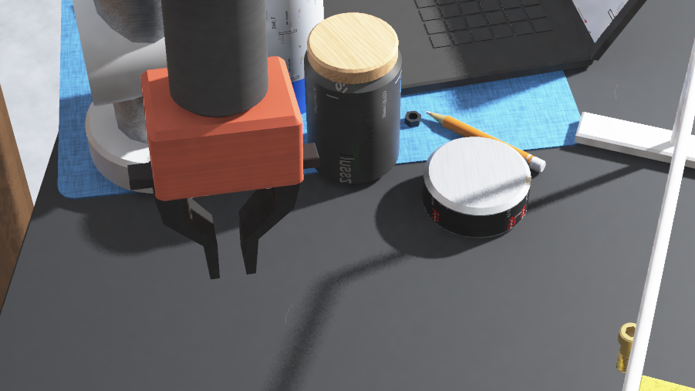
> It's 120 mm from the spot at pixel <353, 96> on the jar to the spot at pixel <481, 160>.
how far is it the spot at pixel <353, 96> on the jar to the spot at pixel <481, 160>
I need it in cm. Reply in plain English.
In the real scene, the spot at pixel <353, 96> on the jar and the spot at pixel <481, 160> are separated by 12 centimeters, point to point.
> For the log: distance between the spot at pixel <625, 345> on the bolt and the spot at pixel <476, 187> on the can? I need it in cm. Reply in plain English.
The spot at pixel <625, 345> on the bolt and the spot at pixel <476, 187> on the can are 22.8 centimeters apart.
